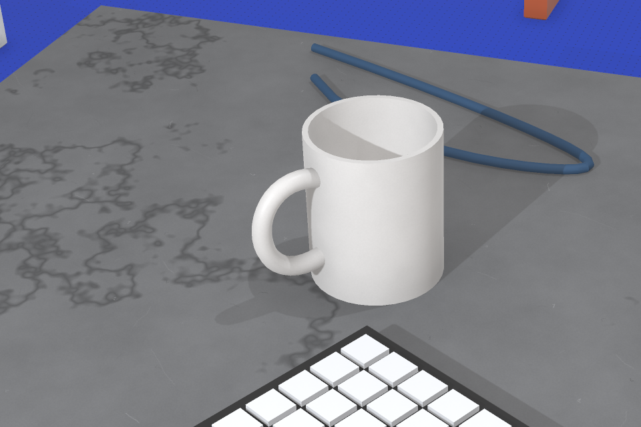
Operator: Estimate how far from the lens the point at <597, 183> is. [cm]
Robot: 79.1 cm
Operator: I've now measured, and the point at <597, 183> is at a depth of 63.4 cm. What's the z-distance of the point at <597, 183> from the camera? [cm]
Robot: 63.4 cm
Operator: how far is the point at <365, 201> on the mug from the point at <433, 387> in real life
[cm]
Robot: 8.2 cm
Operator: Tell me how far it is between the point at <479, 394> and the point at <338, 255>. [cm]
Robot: 8.4 cm
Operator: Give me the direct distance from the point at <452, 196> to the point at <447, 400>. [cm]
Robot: 16 cm
